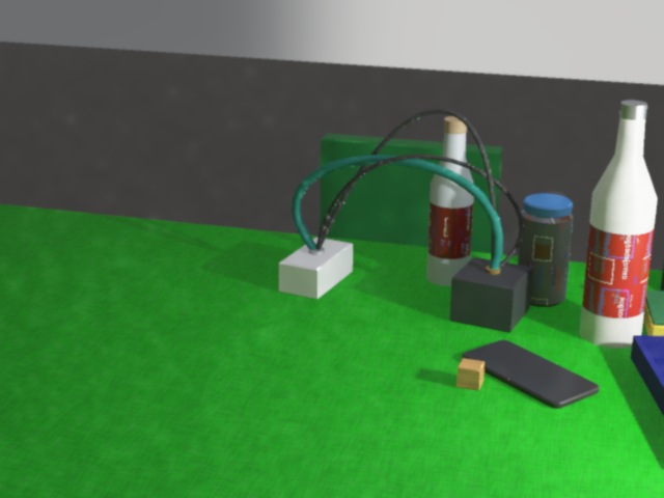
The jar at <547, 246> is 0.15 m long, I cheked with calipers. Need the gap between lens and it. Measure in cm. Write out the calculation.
True size ≈ 15.0 cm (from the question)
Edge pixels: (539, 306), (549, 194)
Size in pixels = √((549 - 539)² + (306 - 194)²) = 112 px
Focal length ≈ 1180 px
Distance from the camera = focal length × true size / size in pixels = 1180 × 15.0 / 112 = 158.0 cm
